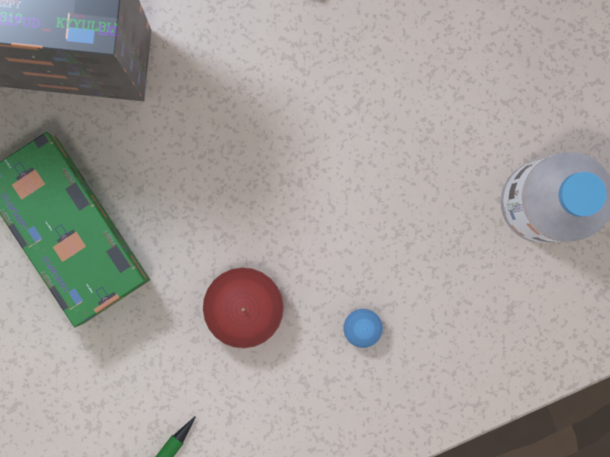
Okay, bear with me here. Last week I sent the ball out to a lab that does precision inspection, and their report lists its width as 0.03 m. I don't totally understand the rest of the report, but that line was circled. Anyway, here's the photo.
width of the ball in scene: 0.03 m.
